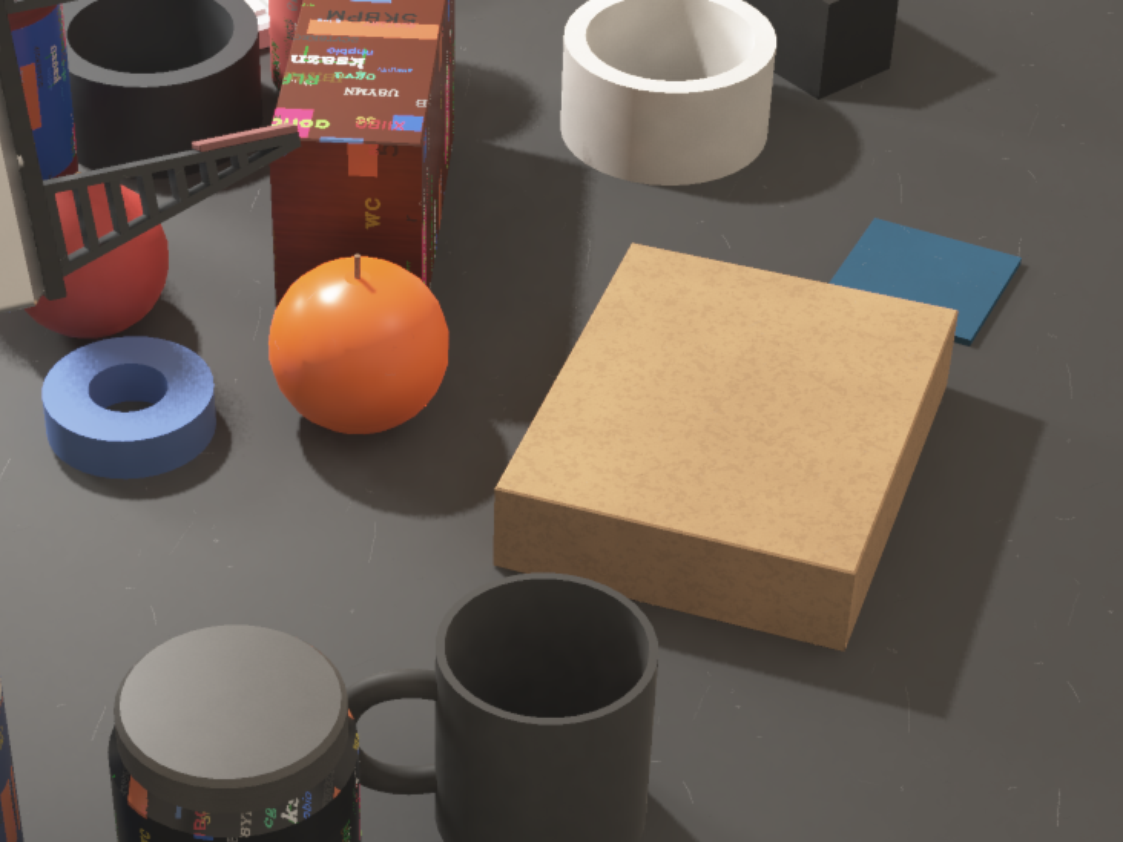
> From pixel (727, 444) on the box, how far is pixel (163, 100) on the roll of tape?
Around 33.3 centimeters
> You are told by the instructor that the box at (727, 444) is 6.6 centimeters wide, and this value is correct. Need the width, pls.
6.6 centimeters
